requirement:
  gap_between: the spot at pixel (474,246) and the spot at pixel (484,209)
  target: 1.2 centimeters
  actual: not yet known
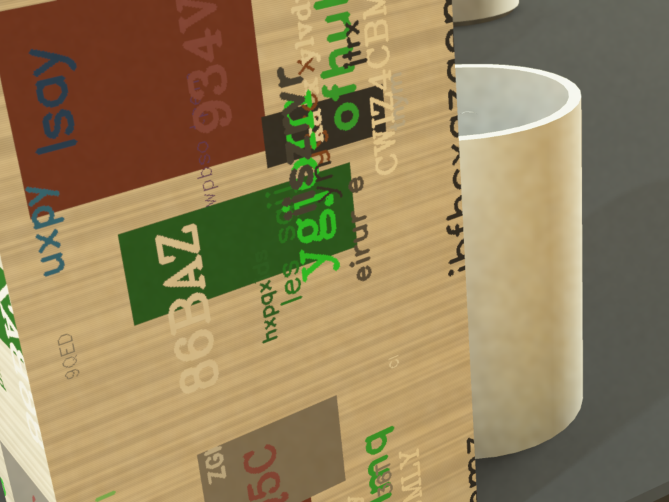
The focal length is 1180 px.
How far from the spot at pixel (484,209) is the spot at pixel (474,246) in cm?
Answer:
1 centimeter
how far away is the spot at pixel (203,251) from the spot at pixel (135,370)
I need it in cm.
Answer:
2.4 centimeters
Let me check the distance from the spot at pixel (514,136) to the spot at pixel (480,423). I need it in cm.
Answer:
7.7 centimeters
